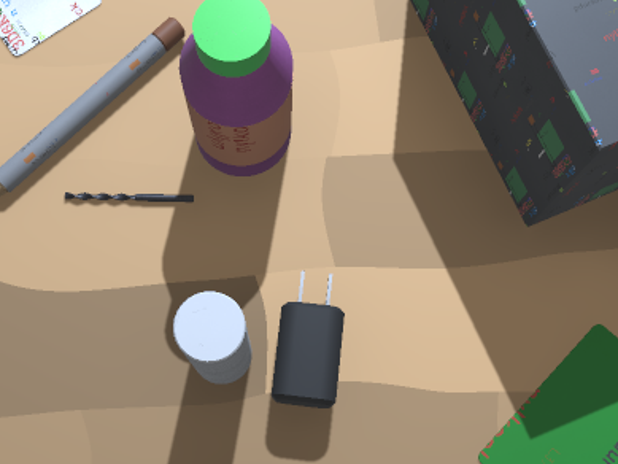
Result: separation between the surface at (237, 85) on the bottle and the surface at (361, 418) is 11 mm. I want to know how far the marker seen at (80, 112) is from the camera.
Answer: 414 mm
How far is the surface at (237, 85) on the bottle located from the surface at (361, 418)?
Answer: It looks closer to 159 mm, so I'd double-check that 11 mm.
